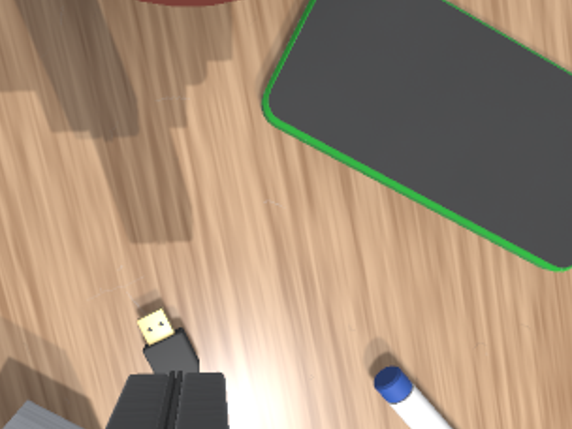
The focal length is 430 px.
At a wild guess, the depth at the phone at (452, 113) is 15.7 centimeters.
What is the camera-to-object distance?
19.4 centimeters
